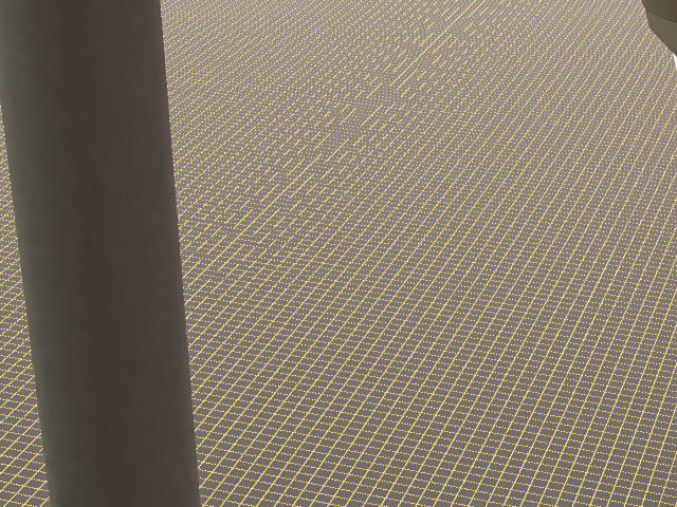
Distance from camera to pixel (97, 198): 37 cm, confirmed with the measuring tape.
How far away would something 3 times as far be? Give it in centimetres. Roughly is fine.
111 cm

